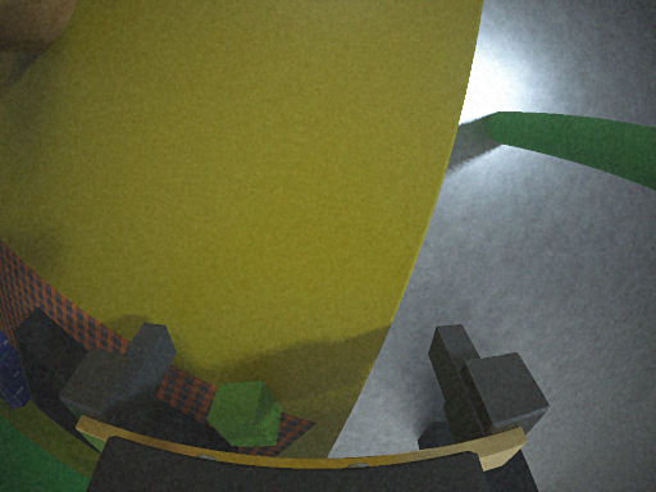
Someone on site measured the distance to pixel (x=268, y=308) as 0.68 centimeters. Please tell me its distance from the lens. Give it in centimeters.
I think there's been a mix-up: it looks like 10.7 centimeters, not 0.68 centimeters.
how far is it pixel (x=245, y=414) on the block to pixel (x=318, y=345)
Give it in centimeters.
around 4.5 centimeters
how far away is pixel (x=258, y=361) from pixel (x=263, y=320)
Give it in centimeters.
around 2.5 centimeters
